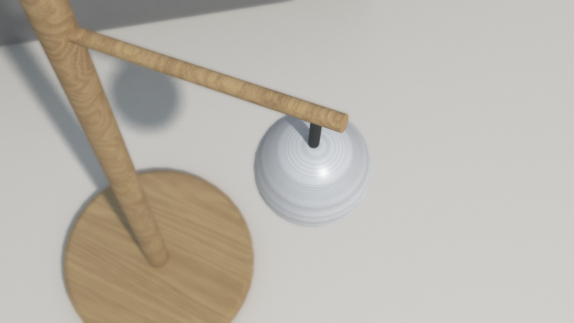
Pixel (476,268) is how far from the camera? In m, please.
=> 0.553
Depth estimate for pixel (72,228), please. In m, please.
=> 0.544
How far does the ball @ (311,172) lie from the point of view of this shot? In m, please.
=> 0.262
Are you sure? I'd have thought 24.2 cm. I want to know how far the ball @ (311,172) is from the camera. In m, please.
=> 0.262
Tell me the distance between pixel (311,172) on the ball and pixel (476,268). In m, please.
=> 0.318
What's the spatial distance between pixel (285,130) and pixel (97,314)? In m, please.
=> 0.296
